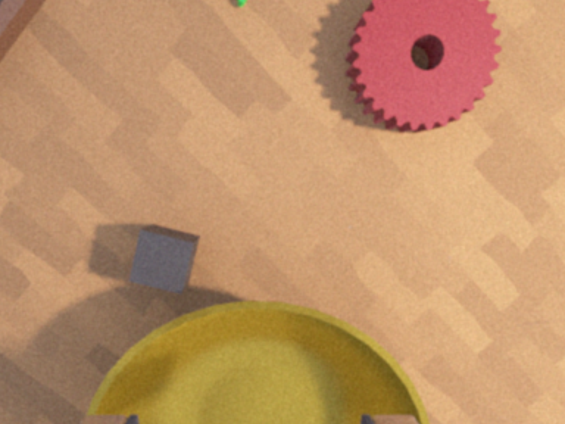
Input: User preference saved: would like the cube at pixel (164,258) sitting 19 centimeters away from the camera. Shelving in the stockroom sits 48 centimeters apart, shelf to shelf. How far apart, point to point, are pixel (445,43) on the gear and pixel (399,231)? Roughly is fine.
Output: Around 8 centimeters, point to point.
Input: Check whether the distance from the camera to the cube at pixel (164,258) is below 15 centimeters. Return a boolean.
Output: false
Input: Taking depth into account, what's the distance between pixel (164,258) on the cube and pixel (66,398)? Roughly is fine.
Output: Roughly 10 centimeters in a straight line.
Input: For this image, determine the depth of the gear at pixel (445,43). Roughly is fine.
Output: It's 18 centimeters away.
